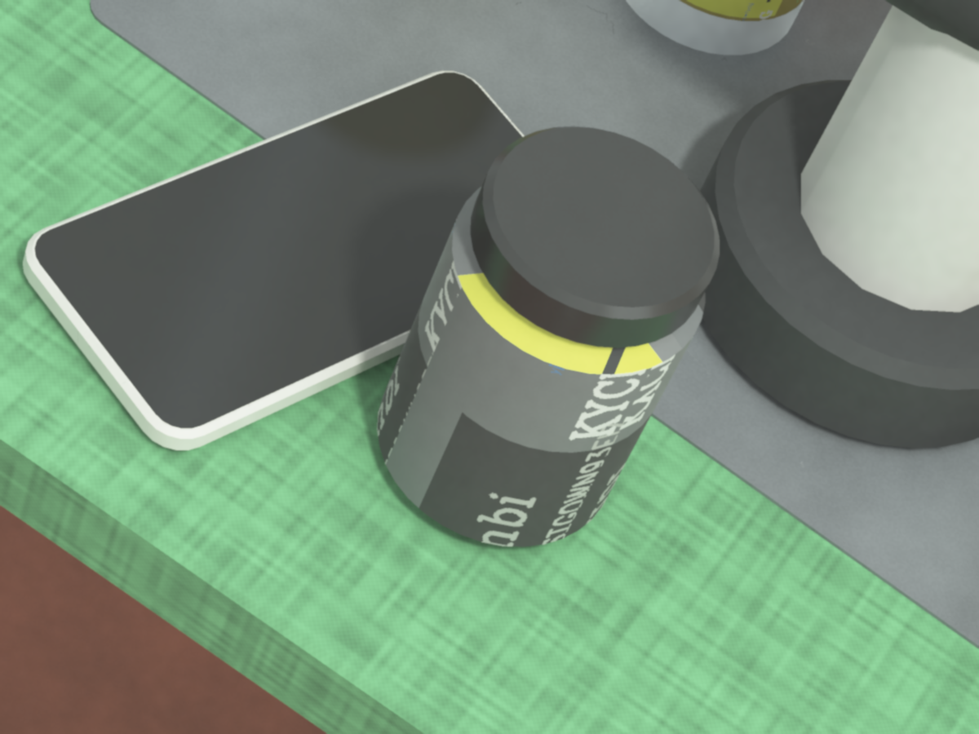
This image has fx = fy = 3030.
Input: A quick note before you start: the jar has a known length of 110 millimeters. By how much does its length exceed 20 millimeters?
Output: 90 millimeters.
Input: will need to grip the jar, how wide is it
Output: 62 millimeters.
